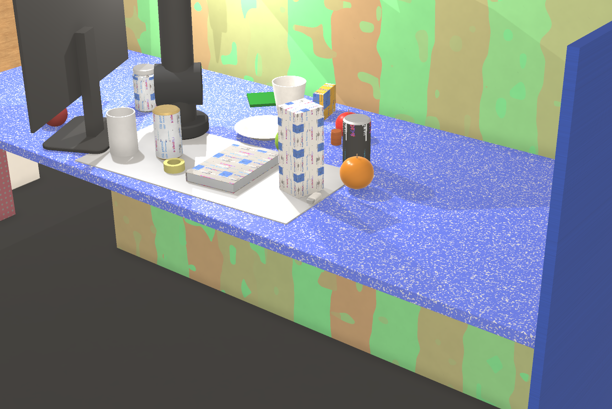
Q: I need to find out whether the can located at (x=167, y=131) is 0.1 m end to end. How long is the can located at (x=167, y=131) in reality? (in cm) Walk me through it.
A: Distance from the camera ≈ 241.3 cm
Edges: (165, 104), (169, 158)
Apparent size = √((169 − 165)² + (158 − 104)²) = 54 px
Focal length ≈ 1000 px
True size = distance from the camera × apparent size ÷ focal length = 241.3 × 54 ÷ 1000 = 13.0 cm
